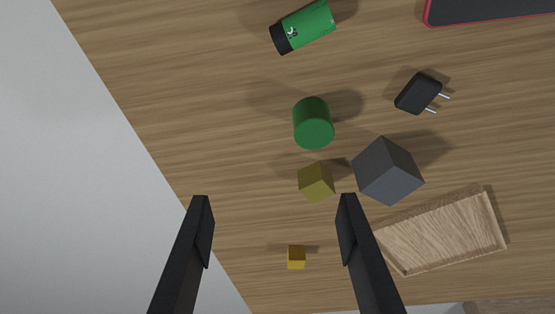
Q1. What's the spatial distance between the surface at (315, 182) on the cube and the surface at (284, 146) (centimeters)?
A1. 5.6 centimetres

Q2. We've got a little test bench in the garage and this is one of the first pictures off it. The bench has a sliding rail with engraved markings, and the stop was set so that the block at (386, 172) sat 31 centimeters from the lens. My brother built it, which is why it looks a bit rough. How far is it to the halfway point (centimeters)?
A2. 15.5 centimetres

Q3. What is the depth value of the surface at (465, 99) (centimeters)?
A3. 30.9 centimetres

